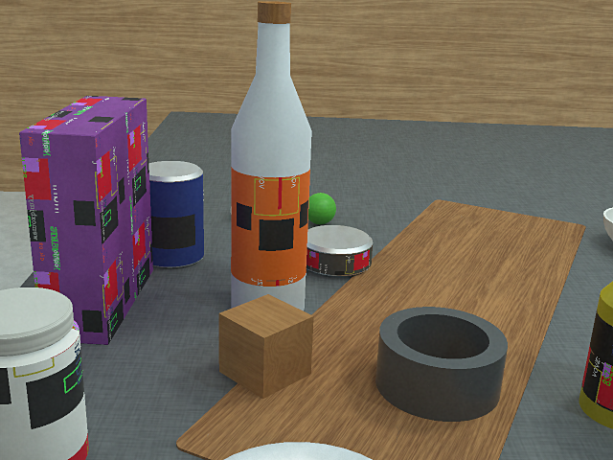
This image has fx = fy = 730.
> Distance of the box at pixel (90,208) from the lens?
Close to 24.5 inches.
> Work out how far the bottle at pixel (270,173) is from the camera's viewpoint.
Roughly 26.2 inches from the viewpoint.
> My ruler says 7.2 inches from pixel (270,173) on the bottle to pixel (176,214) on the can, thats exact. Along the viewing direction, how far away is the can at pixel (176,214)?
31.9 inches from the camera.
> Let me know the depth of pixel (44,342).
The camera is 17.9 inches from pixel (44,342).
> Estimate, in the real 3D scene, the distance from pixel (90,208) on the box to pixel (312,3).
It comes to 119.8 inches.
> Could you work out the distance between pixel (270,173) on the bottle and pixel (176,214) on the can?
According to the information above, 7.2 inches.
